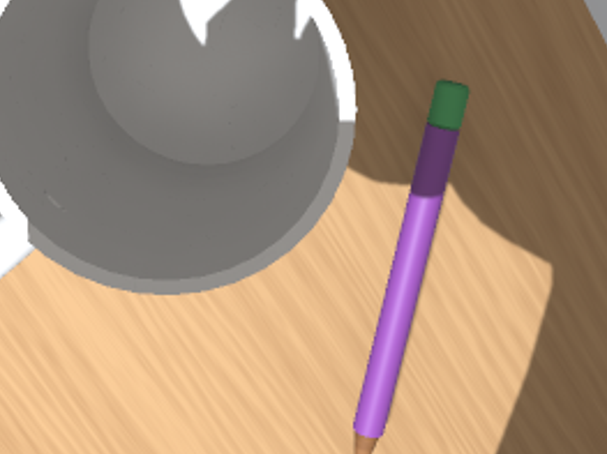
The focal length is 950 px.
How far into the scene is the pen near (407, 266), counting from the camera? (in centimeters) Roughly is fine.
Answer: 28 centimeters
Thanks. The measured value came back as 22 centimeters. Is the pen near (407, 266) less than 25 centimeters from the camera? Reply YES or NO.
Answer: YES
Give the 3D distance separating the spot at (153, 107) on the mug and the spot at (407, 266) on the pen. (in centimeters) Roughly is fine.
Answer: 7 centimeters
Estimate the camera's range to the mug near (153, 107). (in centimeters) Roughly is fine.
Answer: 21 centimeters
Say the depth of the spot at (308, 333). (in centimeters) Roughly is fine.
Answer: 23 centimeters
